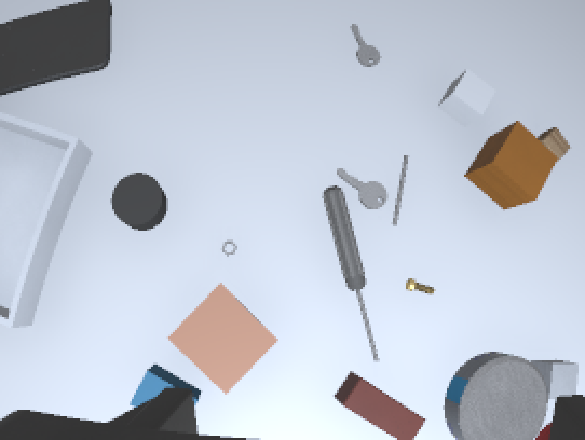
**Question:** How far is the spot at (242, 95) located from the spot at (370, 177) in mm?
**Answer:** 118

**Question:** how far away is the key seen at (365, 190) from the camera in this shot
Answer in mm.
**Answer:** 352

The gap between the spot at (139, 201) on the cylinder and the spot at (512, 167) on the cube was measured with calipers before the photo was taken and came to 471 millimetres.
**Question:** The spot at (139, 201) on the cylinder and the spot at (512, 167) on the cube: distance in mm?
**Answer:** 471

